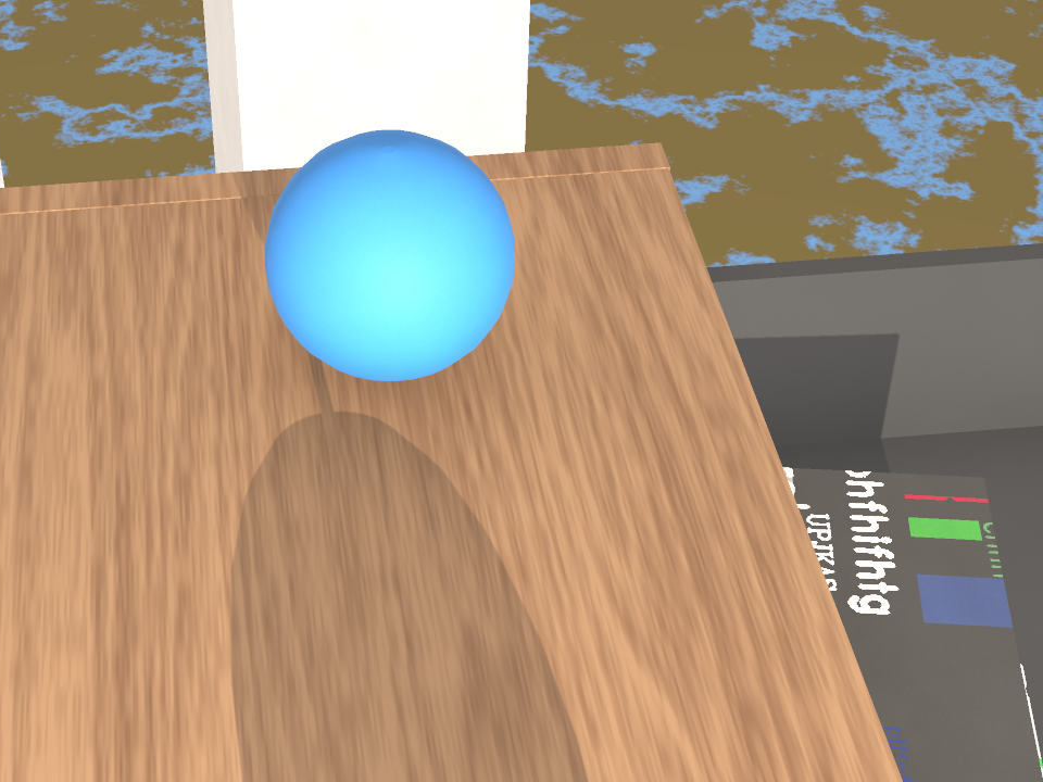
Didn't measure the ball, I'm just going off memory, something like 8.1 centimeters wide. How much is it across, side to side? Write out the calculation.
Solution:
Distance from the camera ≈ 53.9 cm
Endpoints: (265, 255), (514, 255)
Apparent size = 514 − 265 = 249 px
Focal length ≈ 2080 px
Actual size = distance from the camera × apparent size / focal length = 53.9 × 249 / 2080 = 6.5 cm
